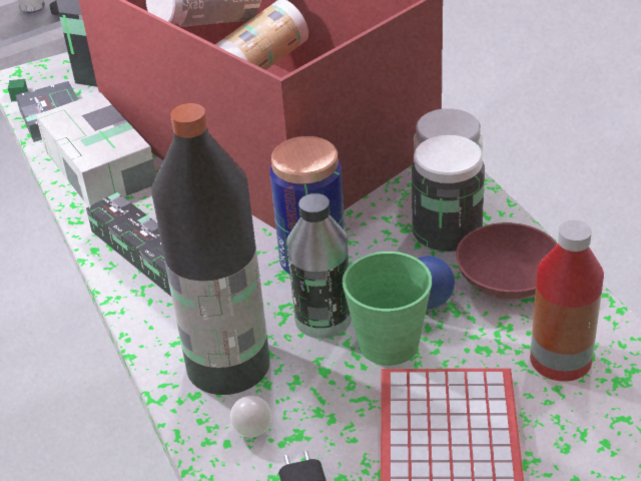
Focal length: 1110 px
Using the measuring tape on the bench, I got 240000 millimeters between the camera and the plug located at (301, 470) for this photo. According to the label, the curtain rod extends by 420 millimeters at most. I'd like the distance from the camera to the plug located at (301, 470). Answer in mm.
Roughly 1023 millimeters. The 240000 millimeters figure must have the wrong number or unit.

